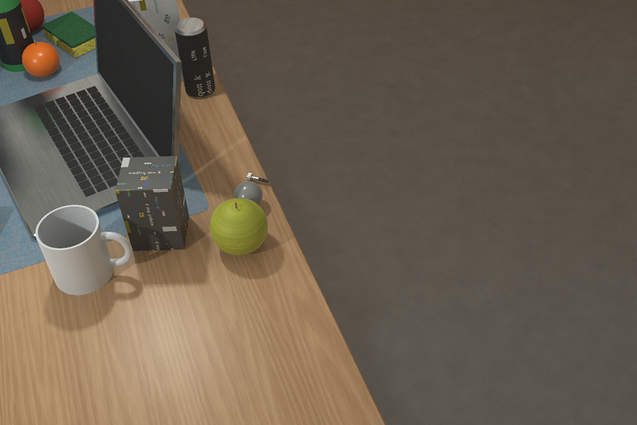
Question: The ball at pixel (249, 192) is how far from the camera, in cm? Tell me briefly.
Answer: The camera is 109.9 centimetres from the ball at pixel (249, 192).

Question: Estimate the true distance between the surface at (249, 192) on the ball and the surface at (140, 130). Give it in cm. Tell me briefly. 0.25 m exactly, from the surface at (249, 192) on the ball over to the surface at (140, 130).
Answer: Straight line: 25 centimetres.

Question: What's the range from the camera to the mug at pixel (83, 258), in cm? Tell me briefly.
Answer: 94.5 centimetres from the camera.

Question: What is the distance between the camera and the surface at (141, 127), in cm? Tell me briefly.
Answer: Depth: 118.5 centimetres.

